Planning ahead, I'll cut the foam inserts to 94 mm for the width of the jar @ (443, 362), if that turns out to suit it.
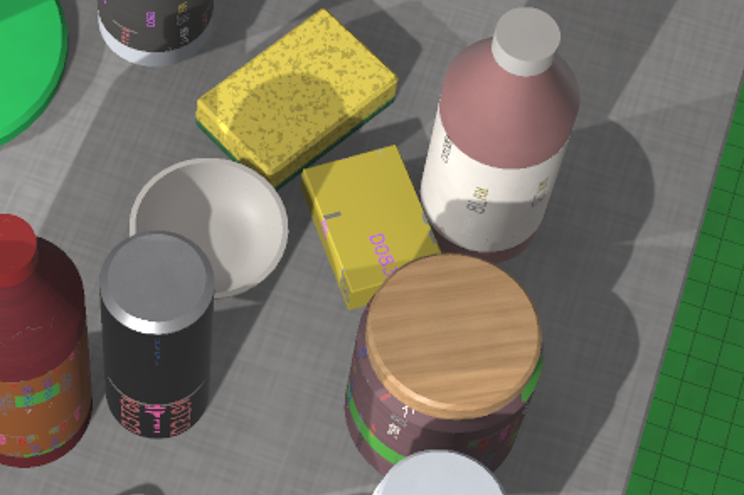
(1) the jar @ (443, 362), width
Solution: 86 mm
